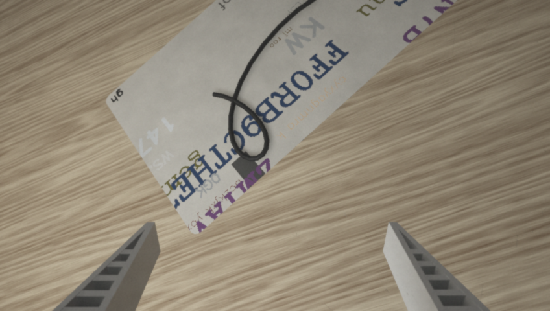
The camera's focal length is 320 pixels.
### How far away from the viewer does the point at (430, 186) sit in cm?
28.8 centimetres

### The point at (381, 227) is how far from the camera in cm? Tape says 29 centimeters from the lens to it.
29 centimetres

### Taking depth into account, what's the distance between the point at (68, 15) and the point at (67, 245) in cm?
37.8 centimetres

